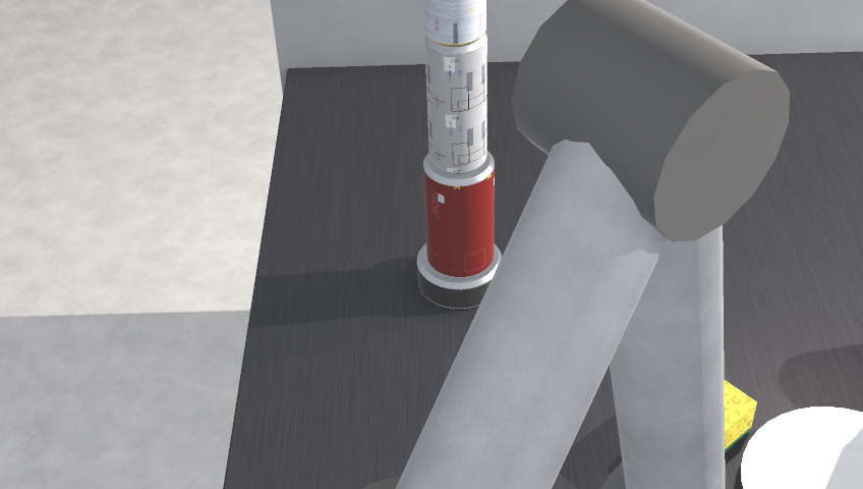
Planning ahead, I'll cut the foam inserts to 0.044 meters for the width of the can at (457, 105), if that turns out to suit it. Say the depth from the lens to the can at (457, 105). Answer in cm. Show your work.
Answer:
Actual size ≈ 5.2 cm
Edge pixels: (428, 104), (487, 102)
Size in pixels = √((487 - 428)² + (104 - 102)²) = 59 px
Focal length ≈ 1170 px
Depth = focal length · actual size / size in pixels = 1170 · 5.2 / 59 = 103.1 cm
